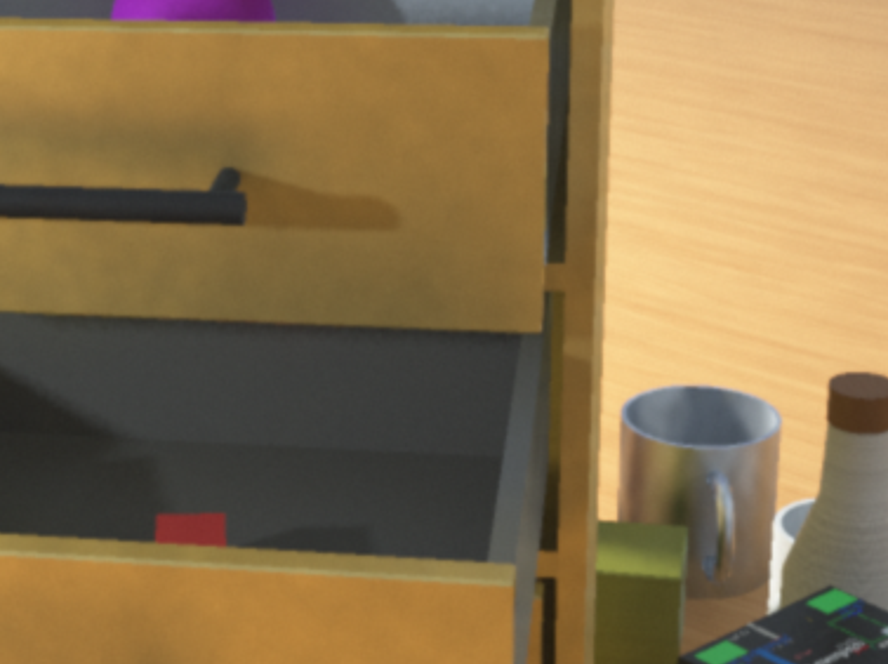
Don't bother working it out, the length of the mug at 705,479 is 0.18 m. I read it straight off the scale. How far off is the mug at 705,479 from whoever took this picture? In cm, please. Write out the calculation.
Real span = 18.0 cm, as given
Endpoints: (693, 599), (702, 387)
Apparent span = sqrt((702 - 693)^2 + (599 - 387)^2) = 212 px
Focal length ≈ 2340 px
Depth = focal length * real span / apparent span = 2340 * 18.0 / 212 = 198.7 cm
